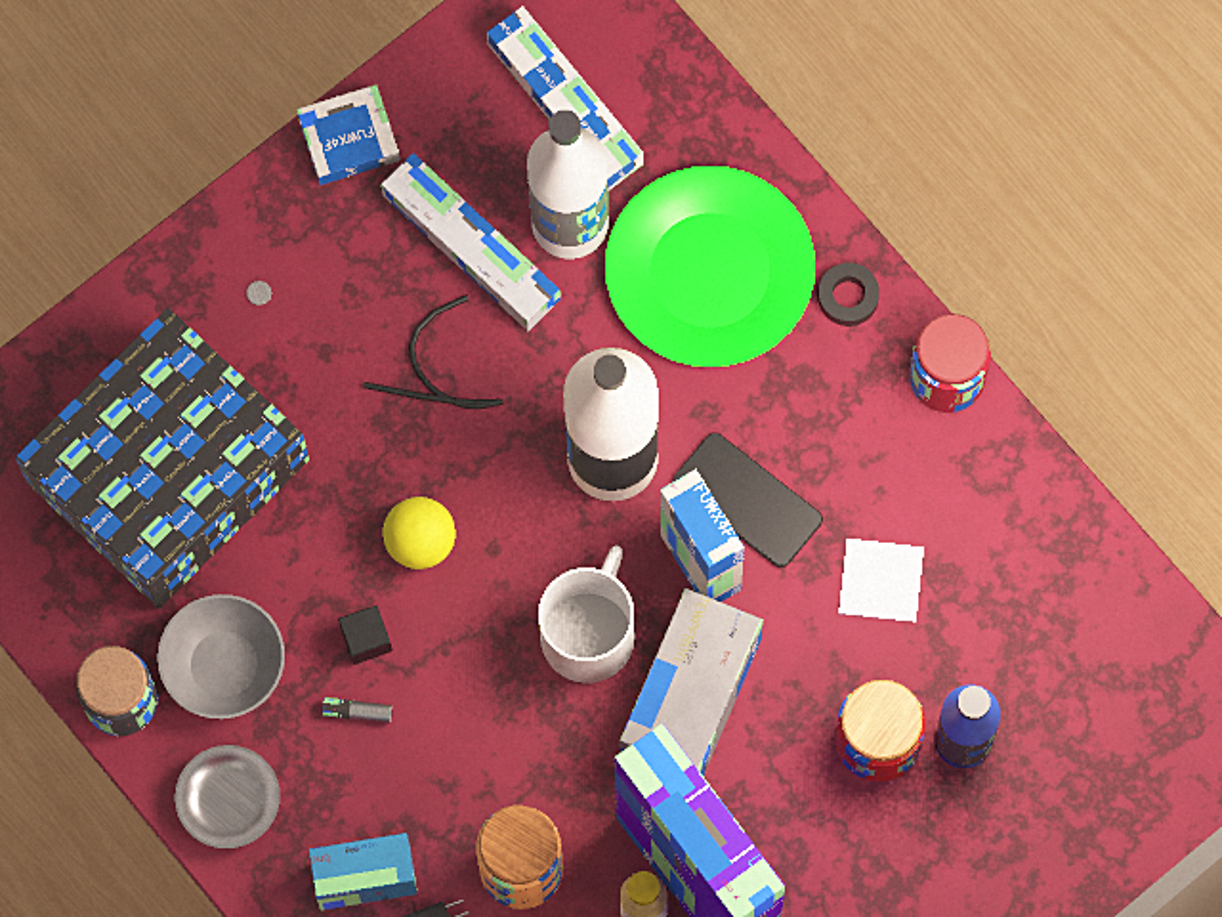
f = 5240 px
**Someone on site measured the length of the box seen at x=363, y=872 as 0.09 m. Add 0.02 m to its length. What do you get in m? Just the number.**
0.11

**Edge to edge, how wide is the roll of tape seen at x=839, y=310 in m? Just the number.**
0.05

